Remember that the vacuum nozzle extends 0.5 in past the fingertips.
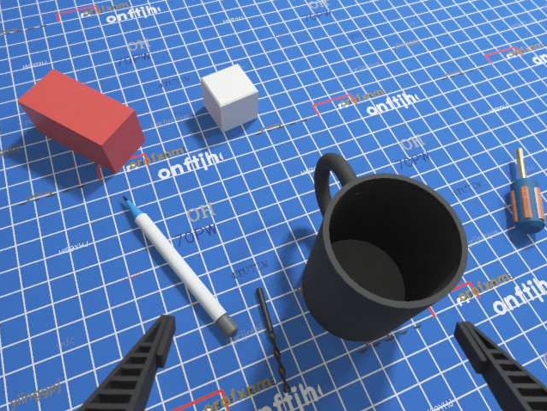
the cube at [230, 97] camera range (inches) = 12.2
